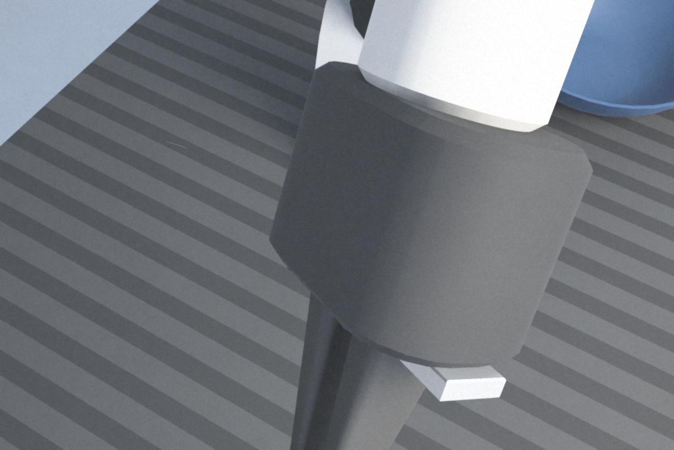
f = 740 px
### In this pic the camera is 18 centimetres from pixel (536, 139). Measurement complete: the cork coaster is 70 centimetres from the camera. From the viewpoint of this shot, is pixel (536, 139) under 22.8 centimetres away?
yes

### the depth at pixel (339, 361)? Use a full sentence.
Pixel (339, 361) is at a depth of 22.8 centimetres.

